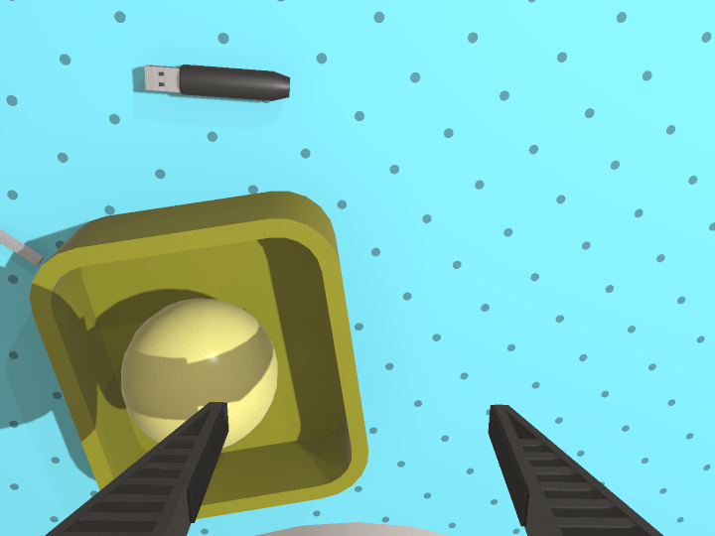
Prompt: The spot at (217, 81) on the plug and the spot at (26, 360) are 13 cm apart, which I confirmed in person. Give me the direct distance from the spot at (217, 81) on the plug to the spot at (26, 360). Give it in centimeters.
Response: 13 cm.

